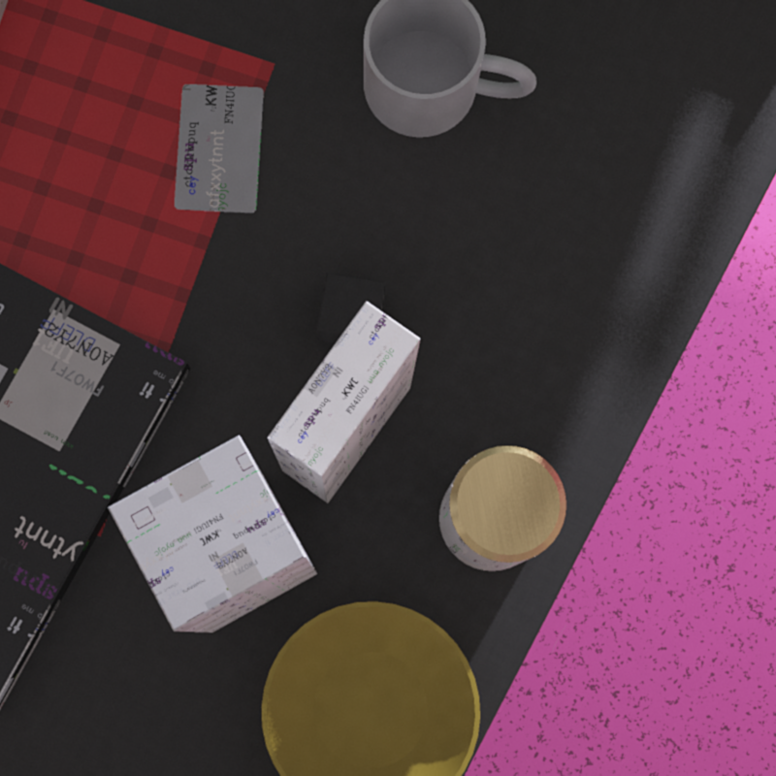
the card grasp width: 5.3 cm
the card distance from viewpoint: 105.3 cm
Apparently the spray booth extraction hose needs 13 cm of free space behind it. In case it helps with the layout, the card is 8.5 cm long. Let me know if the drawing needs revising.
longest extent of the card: 8.5 cm
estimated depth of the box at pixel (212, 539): 80.2 cm
